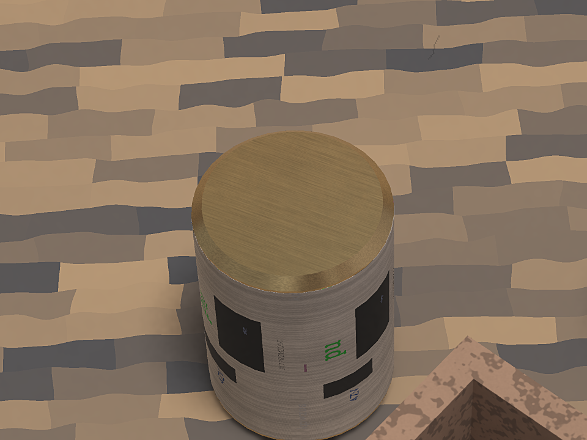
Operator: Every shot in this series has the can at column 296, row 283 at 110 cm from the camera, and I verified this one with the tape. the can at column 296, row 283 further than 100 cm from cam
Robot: yes
